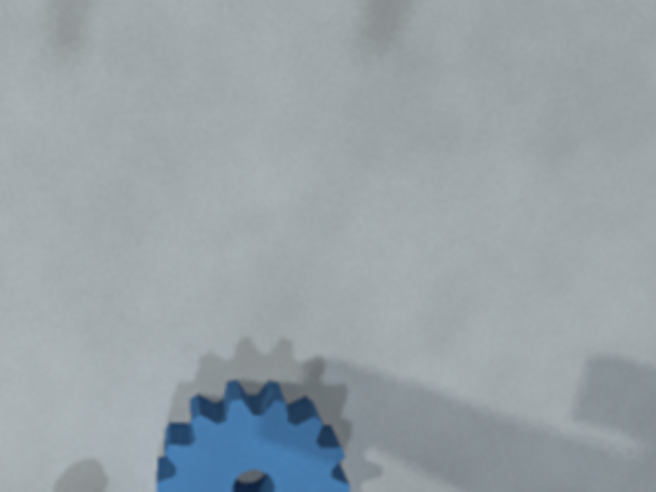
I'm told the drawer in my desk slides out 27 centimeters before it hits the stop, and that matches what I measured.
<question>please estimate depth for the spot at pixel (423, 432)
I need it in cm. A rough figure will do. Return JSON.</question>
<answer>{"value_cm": 23}</answer>
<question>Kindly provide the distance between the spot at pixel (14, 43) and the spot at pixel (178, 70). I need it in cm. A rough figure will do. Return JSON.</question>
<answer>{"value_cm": 4}</answer>
